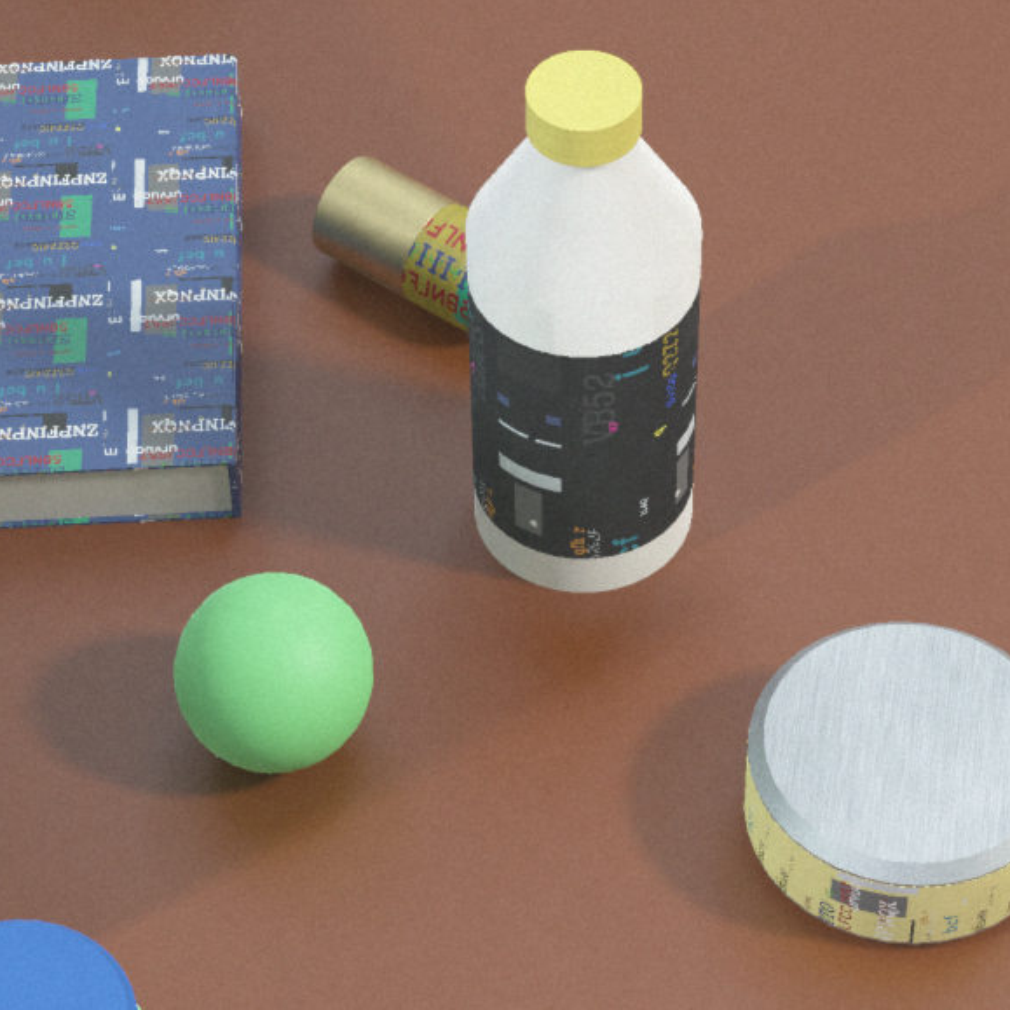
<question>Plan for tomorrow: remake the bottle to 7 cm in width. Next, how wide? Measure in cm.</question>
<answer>6</answer>
